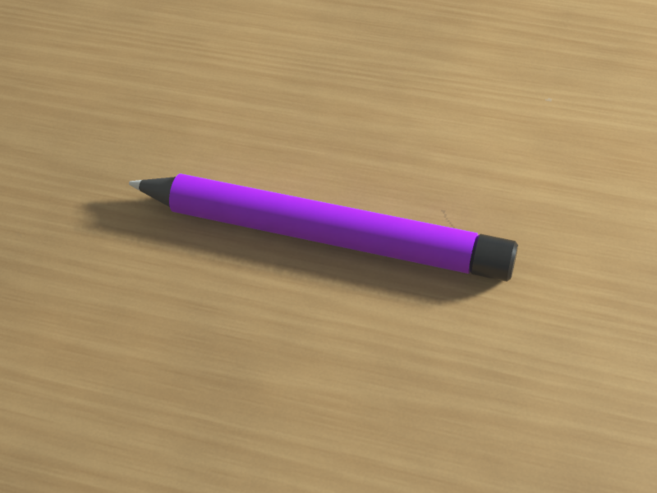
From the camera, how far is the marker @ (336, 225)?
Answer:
311 millimetres
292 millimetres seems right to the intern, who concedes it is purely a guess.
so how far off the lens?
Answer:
311 millimetres
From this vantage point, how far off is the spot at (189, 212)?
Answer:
324 millimetres
